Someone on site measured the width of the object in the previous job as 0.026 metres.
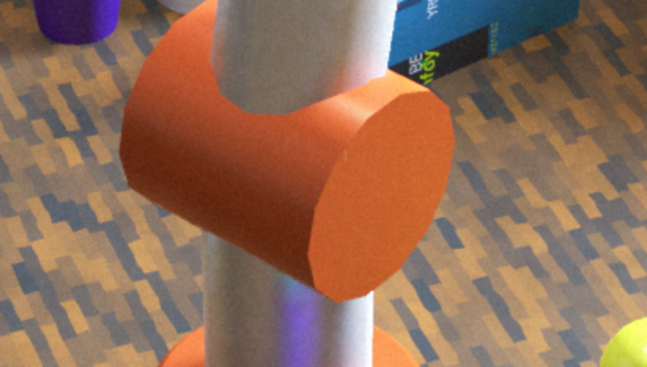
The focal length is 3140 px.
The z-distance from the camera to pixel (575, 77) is 1.85 metres.
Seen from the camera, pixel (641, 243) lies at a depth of 1.73 metres.
